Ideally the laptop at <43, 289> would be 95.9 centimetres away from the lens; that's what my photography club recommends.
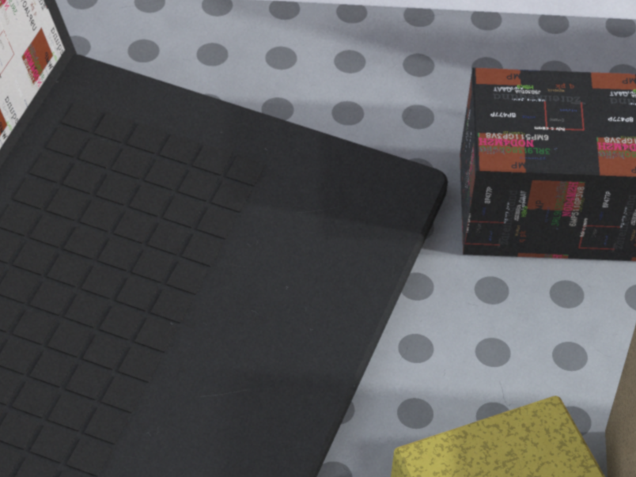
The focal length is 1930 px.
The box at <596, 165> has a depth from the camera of 95.1 centimetres.
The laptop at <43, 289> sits 96.4 centimetres from the camera.
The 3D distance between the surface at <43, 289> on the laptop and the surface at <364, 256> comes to 16.3 centimetres.
